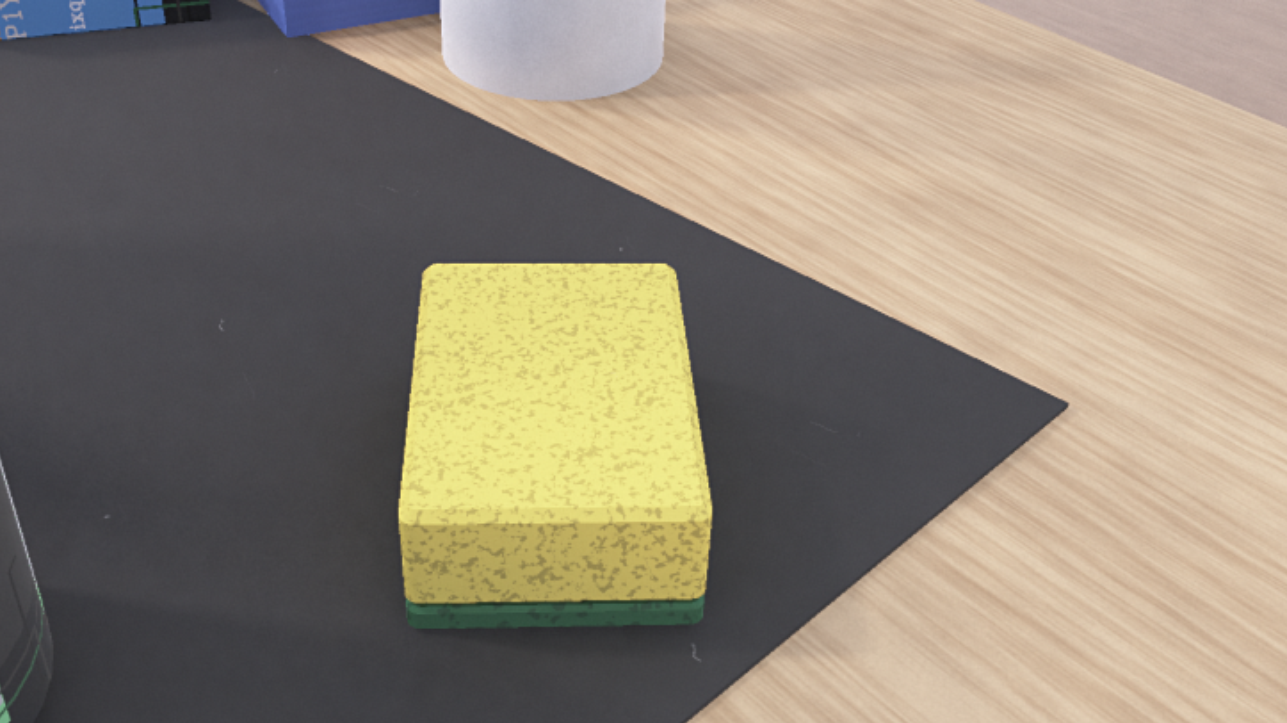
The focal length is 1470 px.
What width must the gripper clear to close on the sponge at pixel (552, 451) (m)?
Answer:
~0.057 m
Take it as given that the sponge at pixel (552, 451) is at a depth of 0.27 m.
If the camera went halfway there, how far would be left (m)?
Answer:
0.135 m
